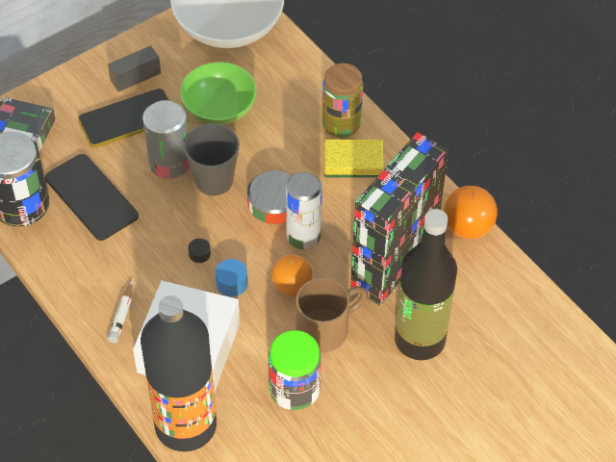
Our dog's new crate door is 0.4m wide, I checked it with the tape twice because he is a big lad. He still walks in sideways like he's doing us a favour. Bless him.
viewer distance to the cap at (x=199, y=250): 2.2m
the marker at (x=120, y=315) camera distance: 2.2m
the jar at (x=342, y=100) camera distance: 2.3m
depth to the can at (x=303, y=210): 2.2m
